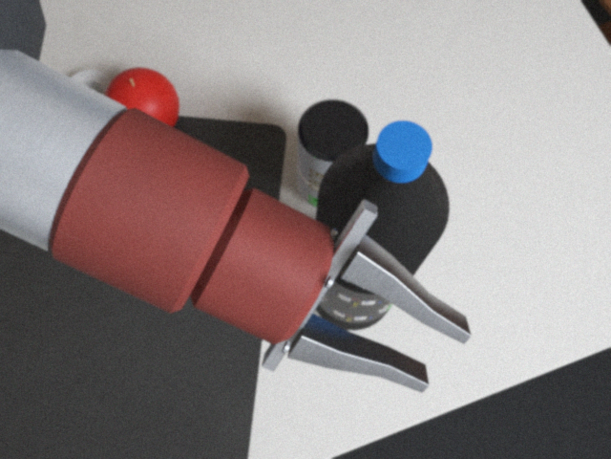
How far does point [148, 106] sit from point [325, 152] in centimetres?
20.4 centimetres
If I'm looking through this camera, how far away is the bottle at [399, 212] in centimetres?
33.8 centimetres
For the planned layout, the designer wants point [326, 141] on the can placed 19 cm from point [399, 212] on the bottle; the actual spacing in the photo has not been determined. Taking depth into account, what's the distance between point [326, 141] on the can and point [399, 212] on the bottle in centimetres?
20 centimetres
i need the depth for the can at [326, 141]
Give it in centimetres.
52.2 centimetres
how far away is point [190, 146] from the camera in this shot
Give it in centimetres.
20.5 centimetres
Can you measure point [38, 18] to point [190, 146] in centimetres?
8.4 centimetres
